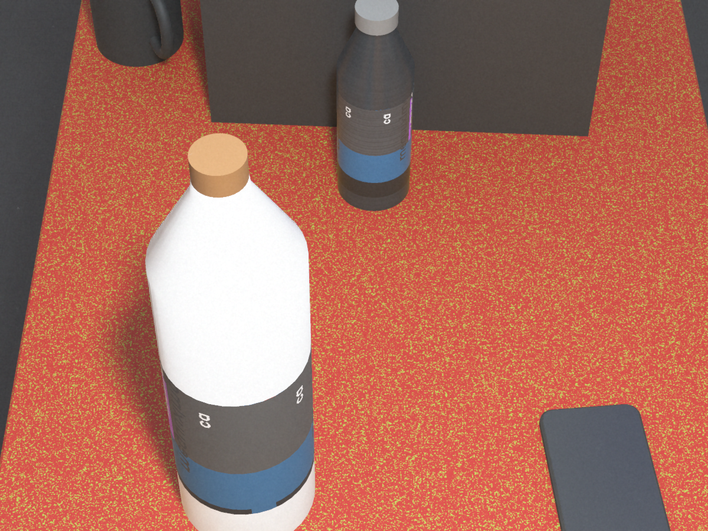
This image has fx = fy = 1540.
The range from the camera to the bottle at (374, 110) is 109 cm.
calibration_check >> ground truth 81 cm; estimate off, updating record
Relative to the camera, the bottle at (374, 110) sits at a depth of 81 cm.
